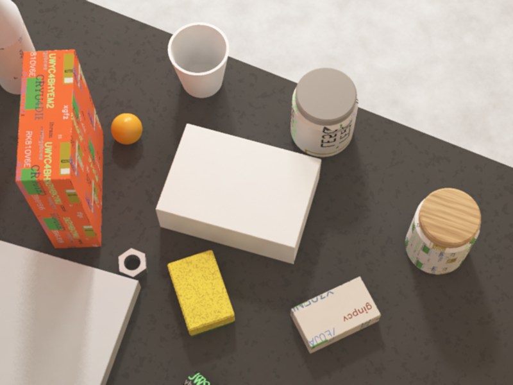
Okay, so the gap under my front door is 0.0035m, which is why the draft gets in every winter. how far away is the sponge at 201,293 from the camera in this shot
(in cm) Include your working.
True size ≈ 9.1 cm
Edge pixels: (189, 256), (213, 329)
Apparent size = sqrt((213 - 189)^2 + (329 - 256)^2) = 77 px
Focal length ≈ 960 px
Distance from the camera = focal length * true size / apparent size = 960 * 9.1 / 77 = 113.5 cm
